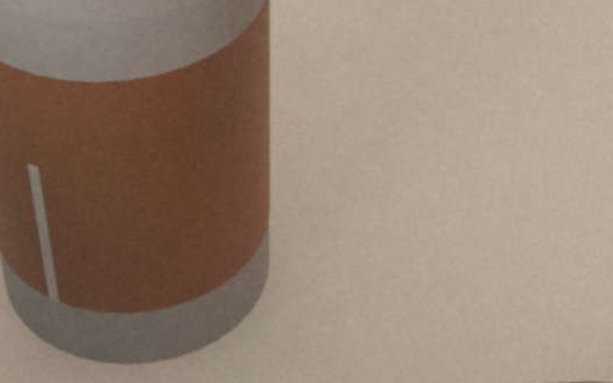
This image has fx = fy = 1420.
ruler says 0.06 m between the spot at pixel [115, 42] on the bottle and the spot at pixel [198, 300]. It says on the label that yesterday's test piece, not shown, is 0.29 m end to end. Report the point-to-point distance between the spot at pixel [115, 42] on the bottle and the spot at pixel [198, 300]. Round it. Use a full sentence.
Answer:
The Euclidean distance from the spot at pixel [115, 42] on the bottle to the spot at pixel [198, 300] measures 0.06 m.
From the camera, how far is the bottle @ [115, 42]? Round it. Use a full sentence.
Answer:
The distance from the camera to the bottle @ [115, 42] is 0.2 m.
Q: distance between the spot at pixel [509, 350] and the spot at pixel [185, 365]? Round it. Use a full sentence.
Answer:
The spot at pixel [509, 350] and the spot at pixel [185, 365] are 0.06 m apart.
